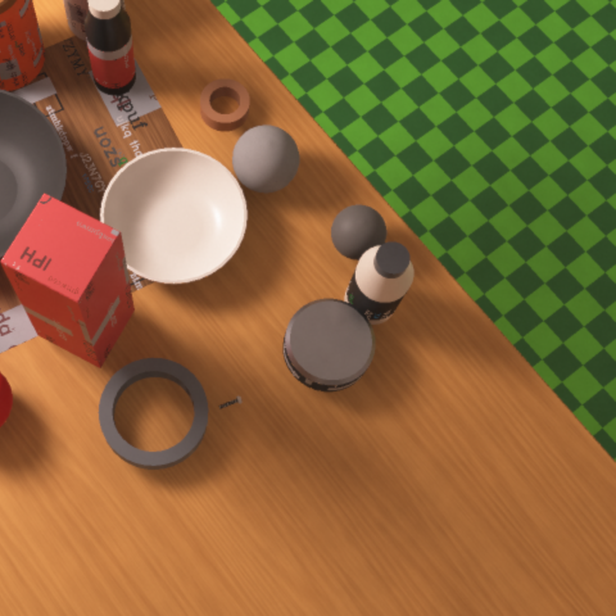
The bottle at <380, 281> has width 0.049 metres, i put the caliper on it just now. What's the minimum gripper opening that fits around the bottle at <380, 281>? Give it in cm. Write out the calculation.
Real span = 4.9 cm (given)
No estimate is needed, so the answer is 4.9 cm.
